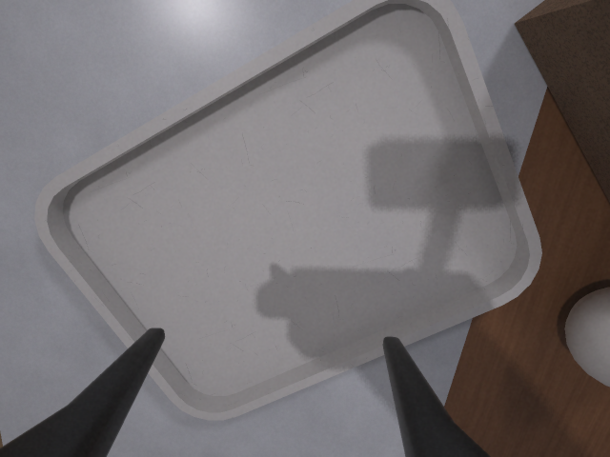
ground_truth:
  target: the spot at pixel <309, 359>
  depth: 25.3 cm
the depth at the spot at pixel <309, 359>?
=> Depth: 25.3 cm.
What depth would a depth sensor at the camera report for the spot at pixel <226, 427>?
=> Depth: 27.7 cm.
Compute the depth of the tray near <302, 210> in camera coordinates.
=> The camera is 21.9 cm from the tray near <302, 210>.
